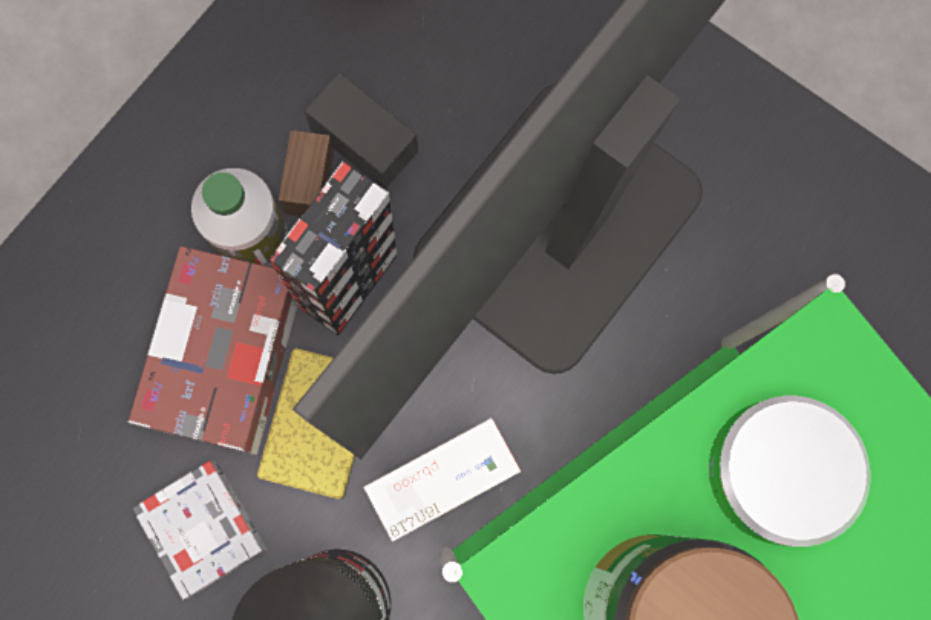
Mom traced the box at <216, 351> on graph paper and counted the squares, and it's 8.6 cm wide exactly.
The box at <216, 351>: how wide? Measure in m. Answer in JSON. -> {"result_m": 0.086}
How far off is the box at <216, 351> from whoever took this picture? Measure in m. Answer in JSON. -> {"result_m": 0.701}
